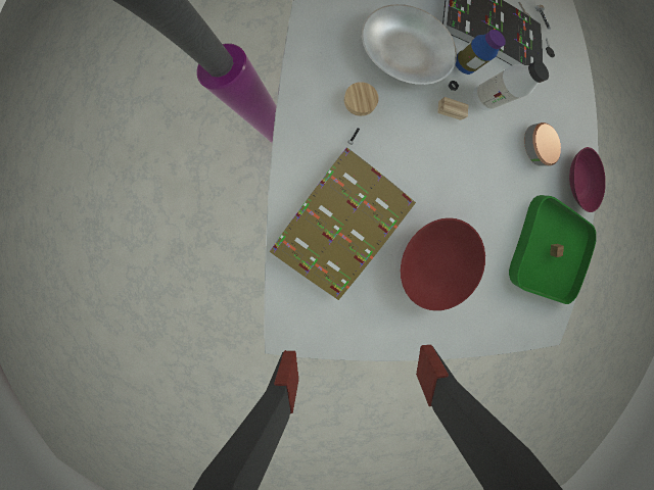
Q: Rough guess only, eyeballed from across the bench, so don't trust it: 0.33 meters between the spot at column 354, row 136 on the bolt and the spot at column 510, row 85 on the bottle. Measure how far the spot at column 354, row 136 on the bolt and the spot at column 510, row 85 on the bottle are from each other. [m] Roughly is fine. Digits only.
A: 0.26
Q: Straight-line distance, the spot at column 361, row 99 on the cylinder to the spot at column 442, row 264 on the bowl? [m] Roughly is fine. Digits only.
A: 0.31
